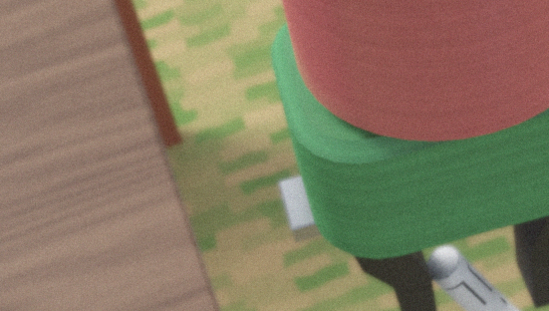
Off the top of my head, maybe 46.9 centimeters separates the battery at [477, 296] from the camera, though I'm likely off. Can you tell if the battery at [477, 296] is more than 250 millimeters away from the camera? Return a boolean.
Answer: True
